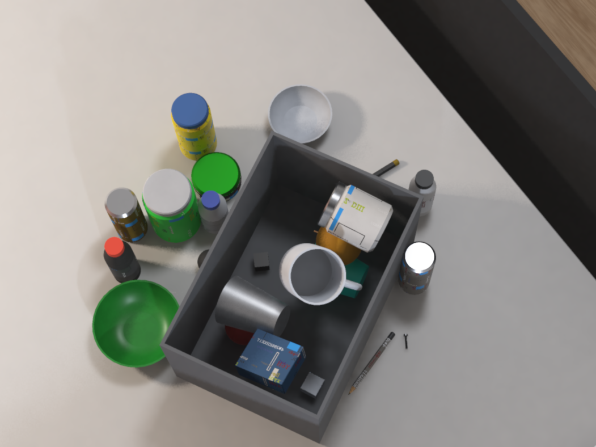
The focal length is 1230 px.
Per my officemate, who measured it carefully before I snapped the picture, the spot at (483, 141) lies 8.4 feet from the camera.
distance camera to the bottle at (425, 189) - 6.9 feet.
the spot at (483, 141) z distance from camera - 8.4 feet.
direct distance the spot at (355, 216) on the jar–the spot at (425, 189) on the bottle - 0.6 feet.
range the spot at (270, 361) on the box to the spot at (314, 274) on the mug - 0.5 feet.
